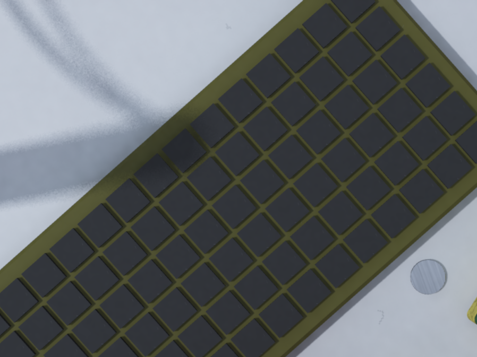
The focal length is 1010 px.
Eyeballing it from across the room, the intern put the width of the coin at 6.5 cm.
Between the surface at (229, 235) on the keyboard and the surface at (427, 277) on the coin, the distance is 10.5 cm.
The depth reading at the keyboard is 51.2 cm.
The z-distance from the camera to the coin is 52.4 cm.
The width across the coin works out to 1.8 cm.
